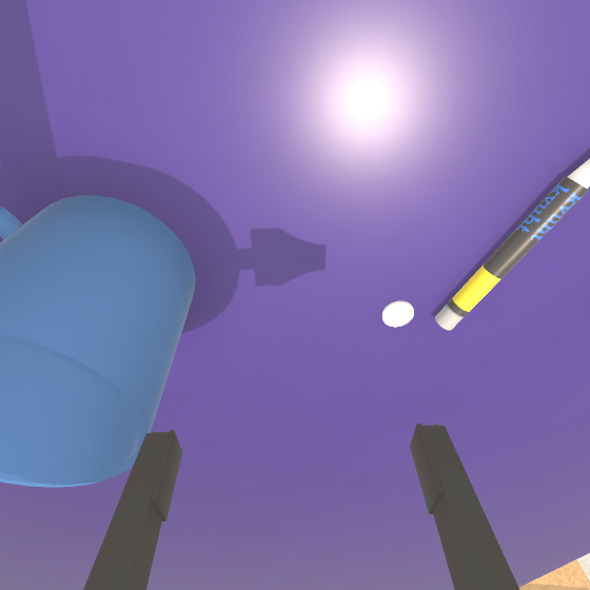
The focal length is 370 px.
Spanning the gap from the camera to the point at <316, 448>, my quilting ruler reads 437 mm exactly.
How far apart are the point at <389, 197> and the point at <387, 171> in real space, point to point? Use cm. approximately 1.9 cm
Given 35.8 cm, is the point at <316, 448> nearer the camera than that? no
